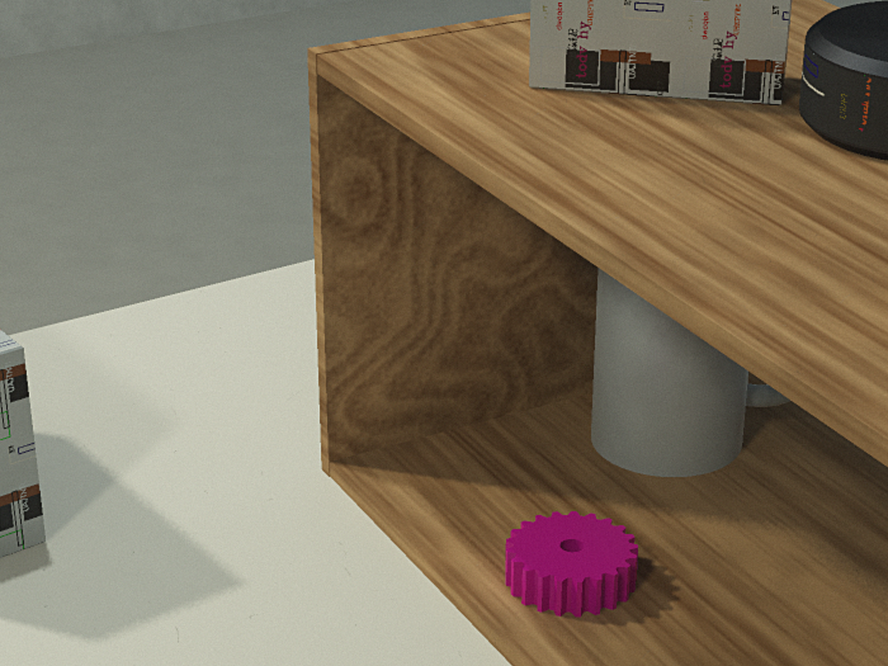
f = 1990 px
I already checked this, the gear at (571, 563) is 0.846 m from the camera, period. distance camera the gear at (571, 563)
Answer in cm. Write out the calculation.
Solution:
Depth = 84.6 cm (from the question)
Answer: 84.6 cm
